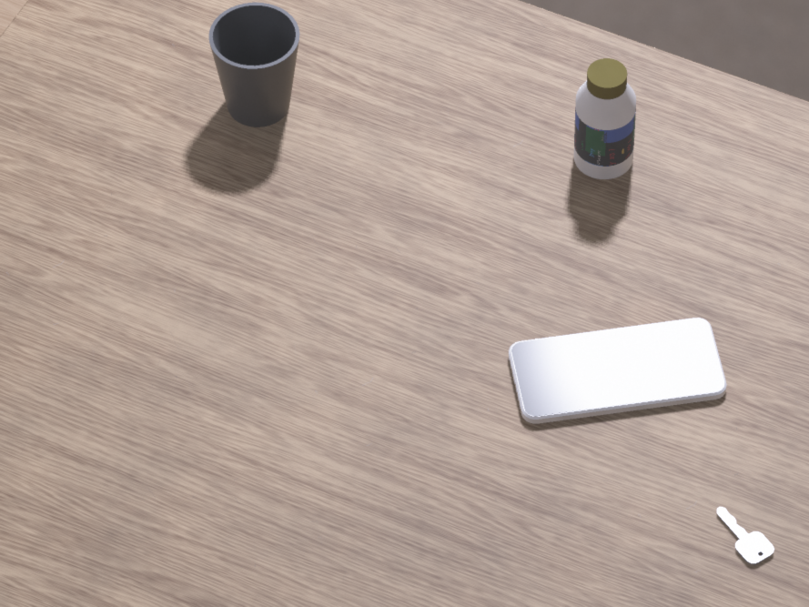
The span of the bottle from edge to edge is 0.04 meters.
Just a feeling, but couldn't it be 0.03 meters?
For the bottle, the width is 0.04 meters.
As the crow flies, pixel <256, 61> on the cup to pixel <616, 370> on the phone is 0.4 meters.
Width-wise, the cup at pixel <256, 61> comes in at 0.06 meters.
